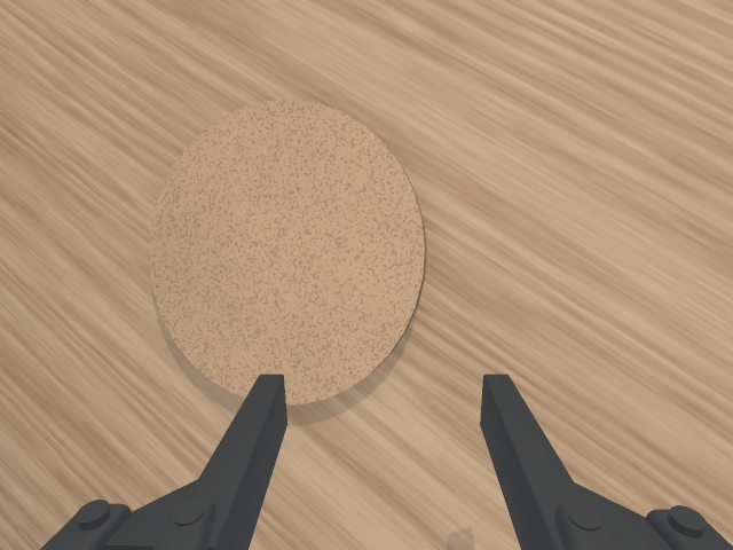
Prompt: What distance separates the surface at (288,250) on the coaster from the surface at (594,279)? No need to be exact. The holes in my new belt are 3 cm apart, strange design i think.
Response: 9 cm

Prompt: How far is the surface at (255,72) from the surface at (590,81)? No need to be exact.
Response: 11 cm

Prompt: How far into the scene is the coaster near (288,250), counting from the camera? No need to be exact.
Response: 15 cm

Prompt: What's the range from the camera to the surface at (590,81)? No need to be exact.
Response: 13 cm

